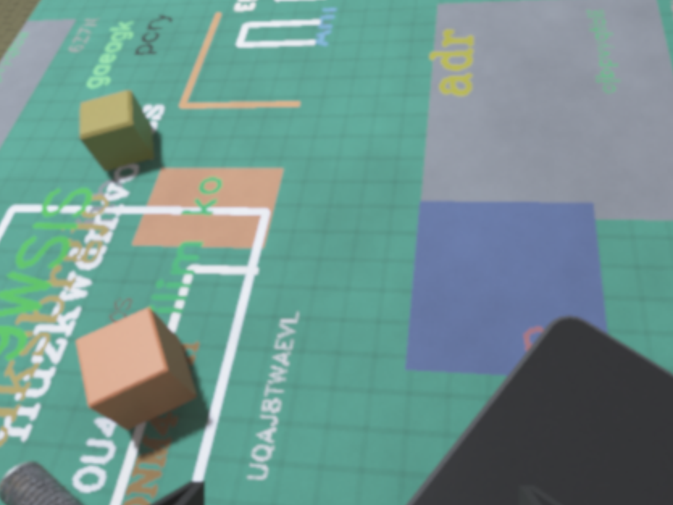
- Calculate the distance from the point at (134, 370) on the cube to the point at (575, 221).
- Roughly 19 centimetres
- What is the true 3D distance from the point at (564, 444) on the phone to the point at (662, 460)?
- Roughly 3.2 centimetres
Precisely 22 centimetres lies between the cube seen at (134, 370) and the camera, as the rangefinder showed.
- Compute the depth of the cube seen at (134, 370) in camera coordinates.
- 22 centimetres
